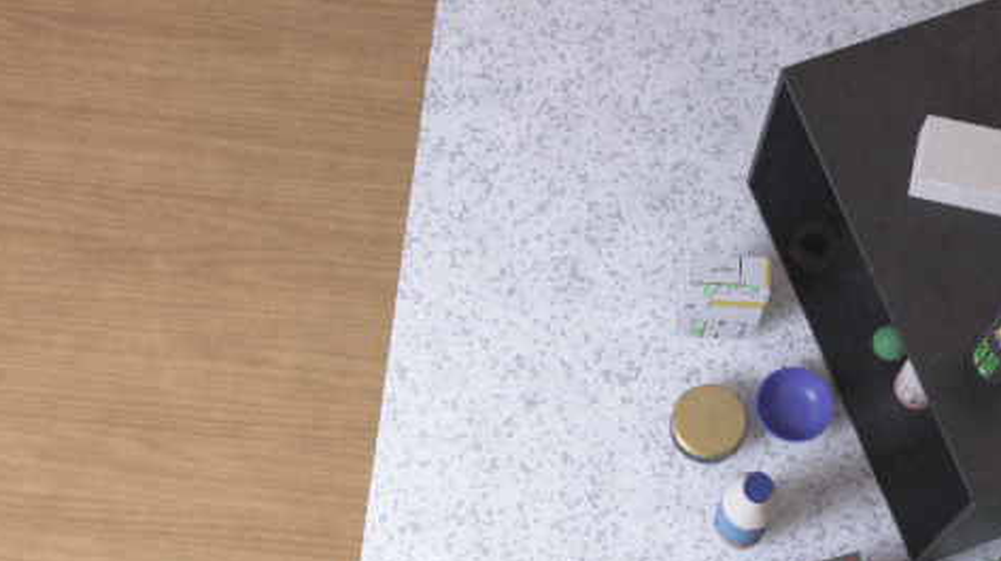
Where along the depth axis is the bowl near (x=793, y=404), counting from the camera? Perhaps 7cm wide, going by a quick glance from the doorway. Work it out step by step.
Actual size ~ 8.5 cm
Opposite edges: (755, 404), (832, 404)
Size in pixels = 832 - 755 = 77 px
Focal length ~ 1940 px
Depth = focal length * actual size / size in pixels = 1940 * 8.5 / 77 = 214.2 cm
